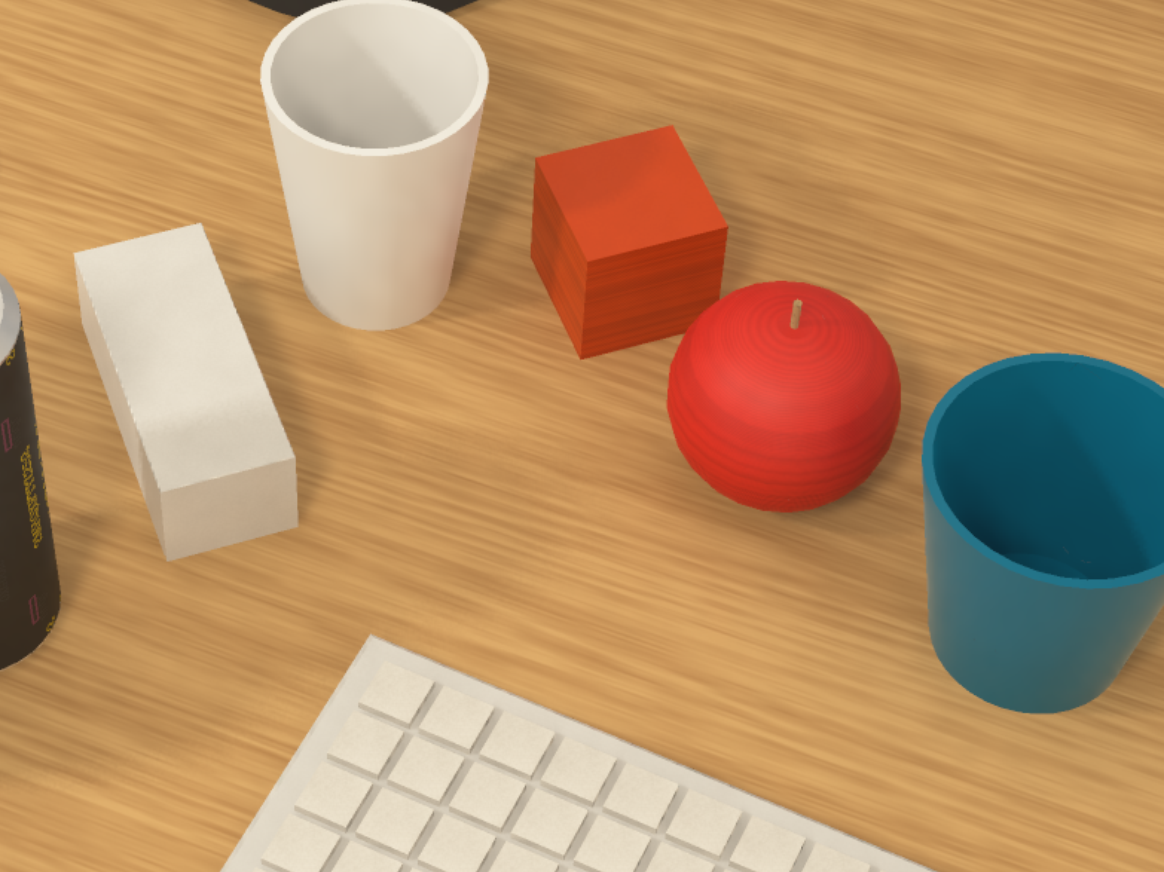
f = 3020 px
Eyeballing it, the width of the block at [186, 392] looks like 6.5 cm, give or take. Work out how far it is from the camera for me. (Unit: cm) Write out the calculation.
Physical size ~ 4.6 cm
Endpoints: (114, 415), (257, 364)
Size in pixels = sqrt((257 - 114)**2 + (415 - 364)**2) = 152 px
Depth = focal length * physical size / size in pixels = 3020 * 4.6 / 152 = 91.4 cm
